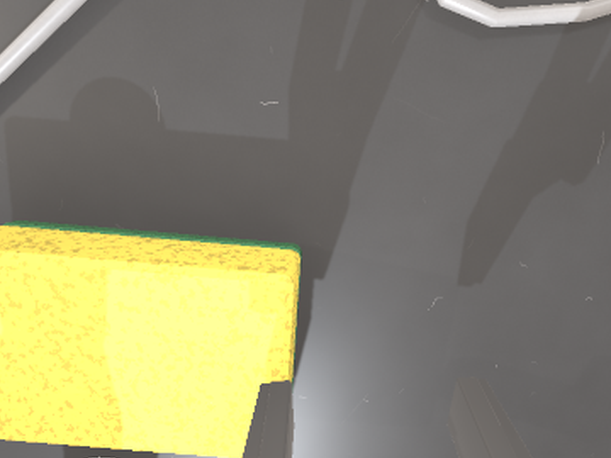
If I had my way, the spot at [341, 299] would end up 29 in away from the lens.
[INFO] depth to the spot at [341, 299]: 5 in.
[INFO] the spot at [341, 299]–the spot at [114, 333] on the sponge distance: 3 in.
